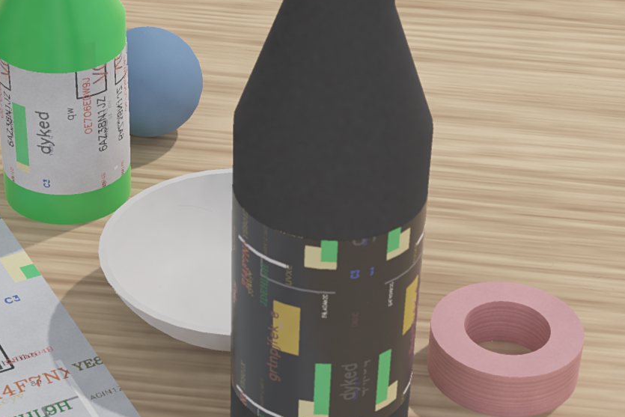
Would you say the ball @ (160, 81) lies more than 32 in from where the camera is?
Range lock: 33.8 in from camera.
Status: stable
Yes
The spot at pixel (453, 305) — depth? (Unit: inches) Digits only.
29.3
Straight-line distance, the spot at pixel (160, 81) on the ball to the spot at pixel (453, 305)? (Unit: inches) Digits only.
8.4
